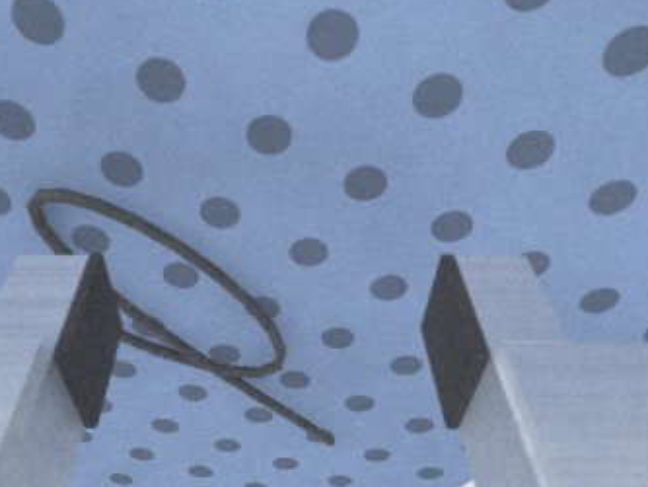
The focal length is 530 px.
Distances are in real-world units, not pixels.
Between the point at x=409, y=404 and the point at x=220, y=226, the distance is 9.4cm.
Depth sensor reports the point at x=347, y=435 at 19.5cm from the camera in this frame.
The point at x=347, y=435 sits 19.5cm from the camera.
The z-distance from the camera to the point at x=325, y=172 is 11.9cm.
